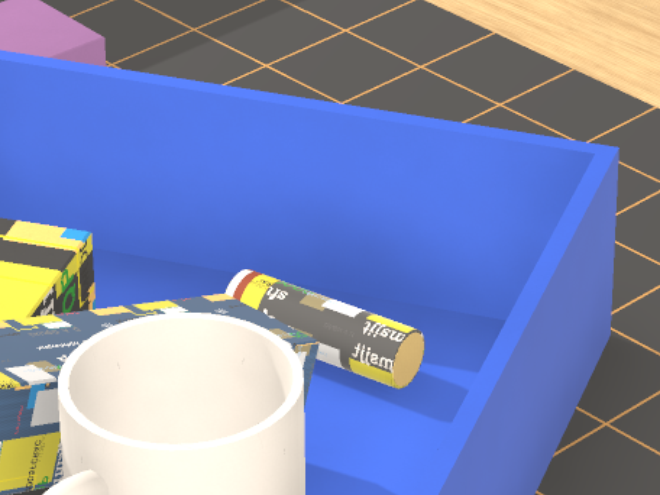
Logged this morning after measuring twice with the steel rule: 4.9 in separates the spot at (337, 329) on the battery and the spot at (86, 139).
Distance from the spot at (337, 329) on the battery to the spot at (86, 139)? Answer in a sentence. Measured point to point, the spot at (337, 329) on the battery and the spot at (86, 139) are 4.9 in apart.
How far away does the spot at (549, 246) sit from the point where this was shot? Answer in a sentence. The distance between the lens and the spot at (549, 246) is 37.5 in.
